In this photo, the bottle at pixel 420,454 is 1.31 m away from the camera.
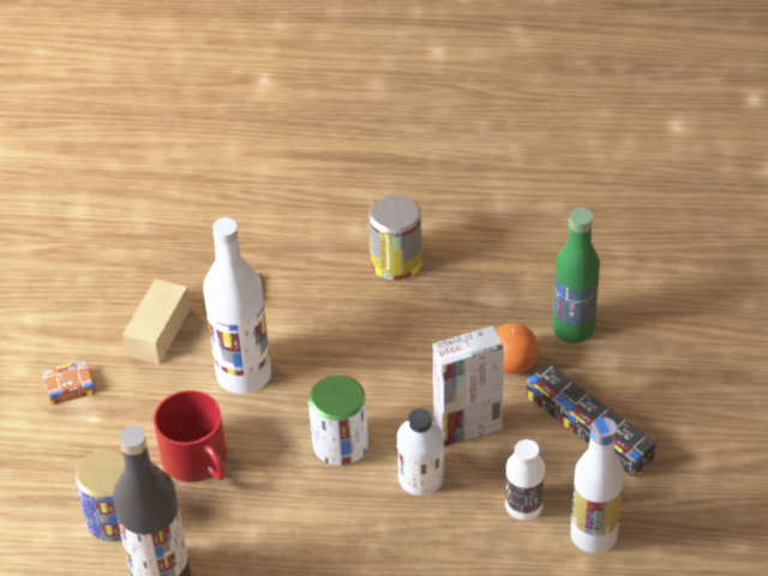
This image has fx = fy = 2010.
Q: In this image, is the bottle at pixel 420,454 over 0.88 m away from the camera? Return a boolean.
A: true
